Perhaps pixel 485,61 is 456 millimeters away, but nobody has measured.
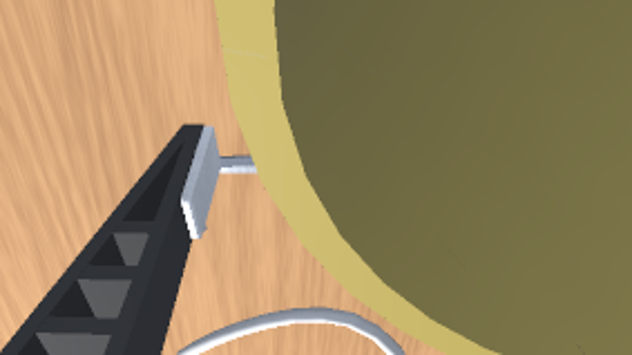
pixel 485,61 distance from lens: 85 millimeters
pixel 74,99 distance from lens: 189 millimeters
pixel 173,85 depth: 181 millimeters
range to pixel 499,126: 77 millimeters
